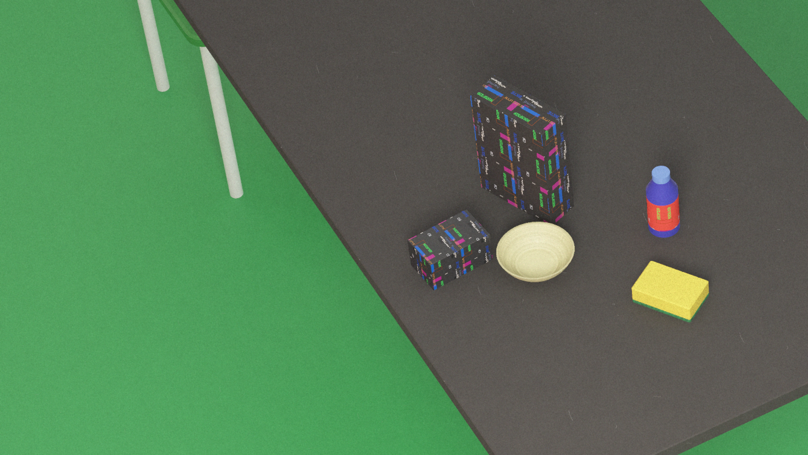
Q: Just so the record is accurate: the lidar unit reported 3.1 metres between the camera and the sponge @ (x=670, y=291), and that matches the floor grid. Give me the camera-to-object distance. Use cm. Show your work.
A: Depth = 310.0 cm (from the question)
No estimate is needed, so the answer is 310.0 cm.
